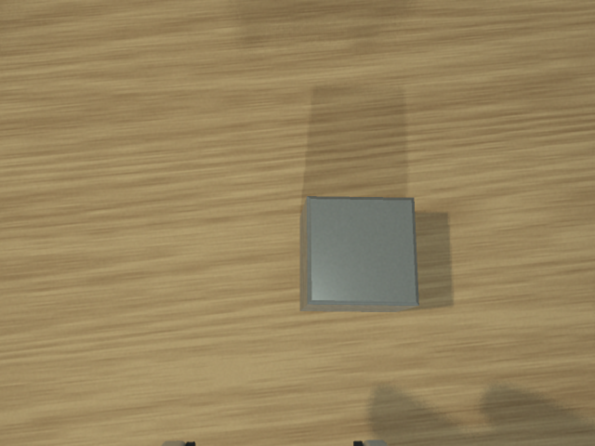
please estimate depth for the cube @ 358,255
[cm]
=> Around 18.4 centimeters.
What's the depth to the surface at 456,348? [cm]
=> The camera is 21.4 centimeters from the surface at 456,348.
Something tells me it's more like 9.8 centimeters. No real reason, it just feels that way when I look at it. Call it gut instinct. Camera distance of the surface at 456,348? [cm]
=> The surface at 456,348 sits about 21.4 centimeters away.
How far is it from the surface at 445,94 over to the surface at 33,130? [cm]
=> About 16.5 centimeters.
